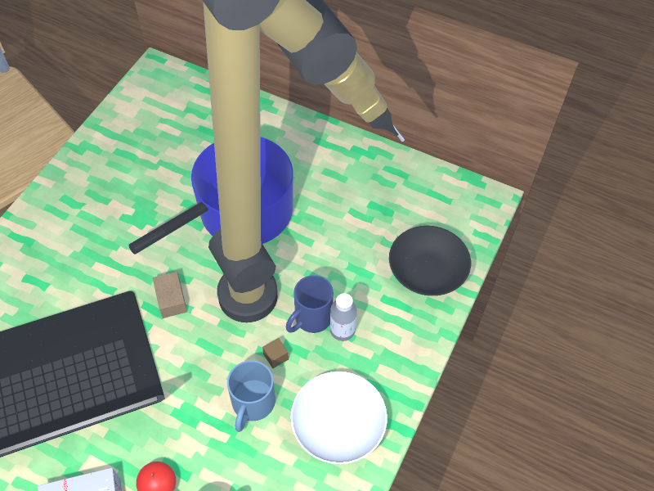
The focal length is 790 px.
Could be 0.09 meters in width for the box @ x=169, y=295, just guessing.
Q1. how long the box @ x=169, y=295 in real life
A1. 0.08 meters.

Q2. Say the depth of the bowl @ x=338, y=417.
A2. 1.41 meters.

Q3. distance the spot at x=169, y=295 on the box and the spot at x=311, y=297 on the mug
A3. 0.27 meters.

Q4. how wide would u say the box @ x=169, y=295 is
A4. 0.05 meters.

